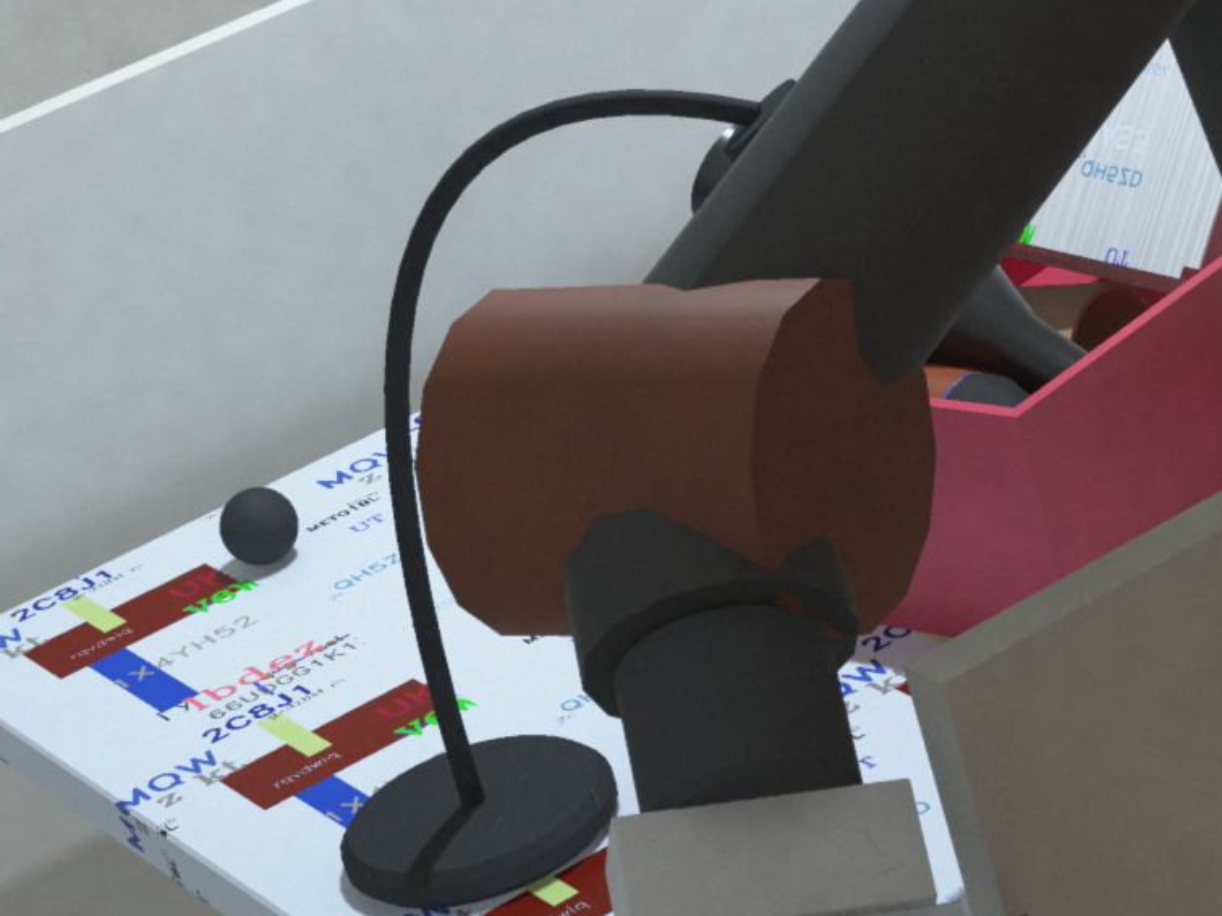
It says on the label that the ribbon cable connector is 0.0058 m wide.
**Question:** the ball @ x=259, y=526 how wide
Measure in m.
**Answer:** Probably around 0.04 m.

